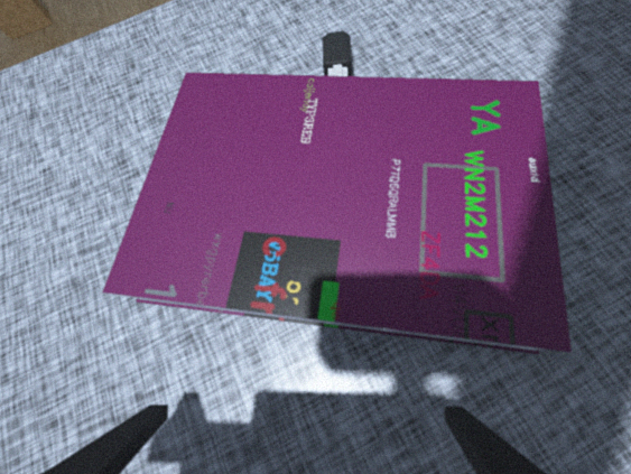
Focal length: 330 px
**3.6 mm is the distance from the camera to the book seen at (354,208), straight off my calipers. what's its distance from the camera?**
It looks closer to 150 mm, so I'd double-check that 3.6 mm.

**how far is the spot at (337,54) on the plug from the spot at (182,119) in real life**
About 101 mm apart.

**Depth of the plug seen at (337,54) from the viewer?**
That's 200 mm.

